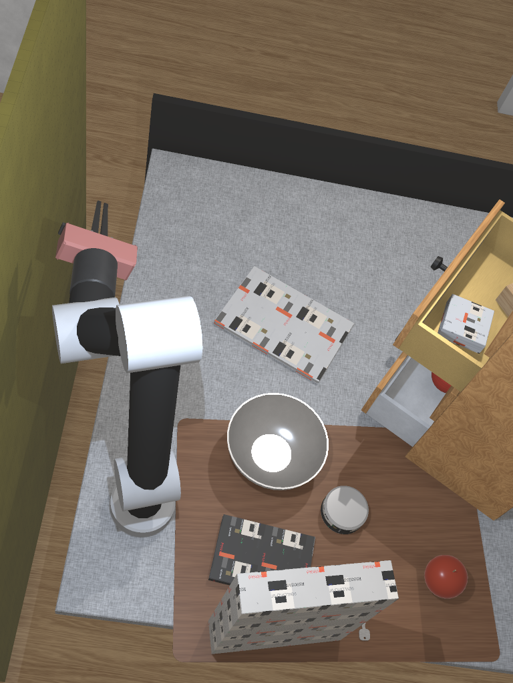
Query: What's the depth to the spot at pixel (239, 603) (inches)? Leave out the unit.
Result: 45.5
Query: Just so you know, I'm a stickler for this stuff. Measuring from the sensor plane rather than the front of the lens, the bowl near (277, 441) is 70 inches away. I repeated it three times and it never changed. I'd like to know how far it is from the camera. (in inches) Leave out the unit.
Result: 70
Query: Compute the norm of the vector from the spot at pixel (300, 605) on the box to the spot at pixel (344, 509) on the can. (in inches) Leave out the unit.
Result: 17.4
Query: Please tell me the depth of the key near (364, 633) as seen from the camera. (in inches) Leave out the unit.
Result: 63.5
